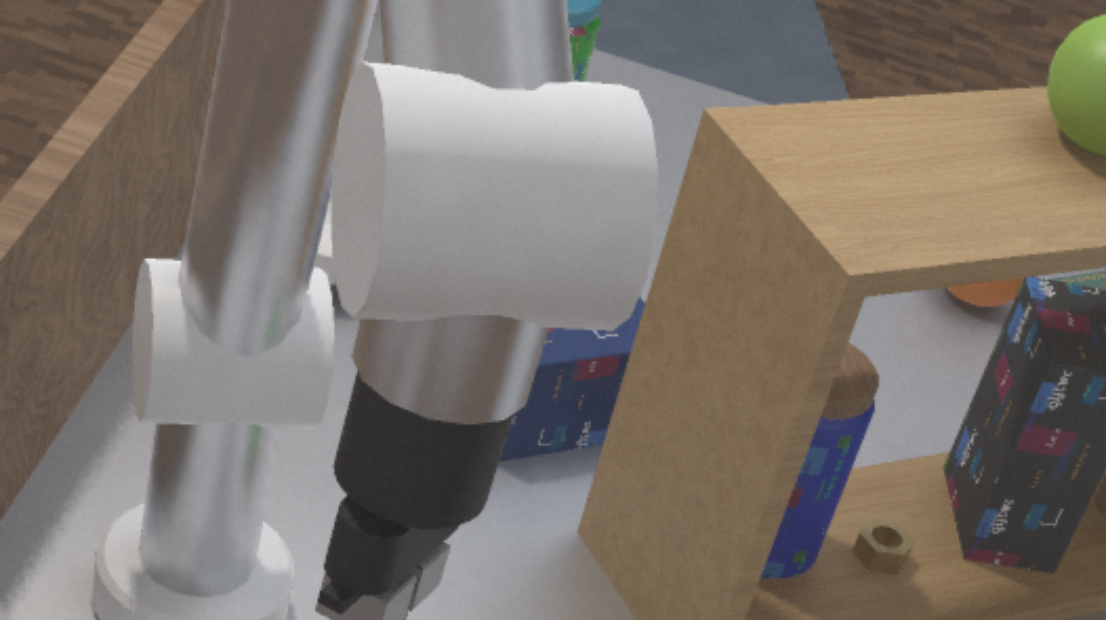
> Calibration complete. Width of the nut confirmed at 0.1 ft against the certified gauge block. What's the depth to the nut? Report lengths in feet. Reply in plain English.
Depth: 4.2 ft.
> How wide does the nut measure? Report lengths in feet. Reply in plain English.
I'll go with the given 0.1 ft.
